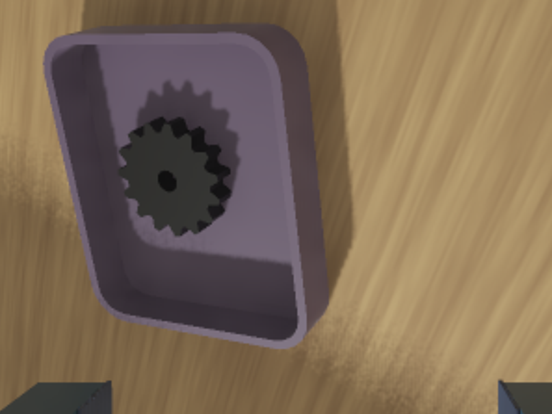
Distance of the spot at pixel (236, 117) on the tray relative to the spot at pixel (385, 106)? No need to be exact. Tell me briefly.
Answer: It's about 6 cm.
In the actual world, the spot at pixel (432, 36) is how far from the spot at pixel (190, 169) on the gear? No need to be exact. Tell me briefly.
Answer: Roughly 10 cm in a straight line.
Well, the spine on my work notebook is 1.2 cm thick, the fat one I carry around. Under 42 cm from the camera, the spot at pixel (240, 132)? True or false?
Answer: true
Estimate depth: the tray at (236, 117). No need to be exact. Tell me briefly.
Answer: The camera is 27 cm from the tray at (236, 117).
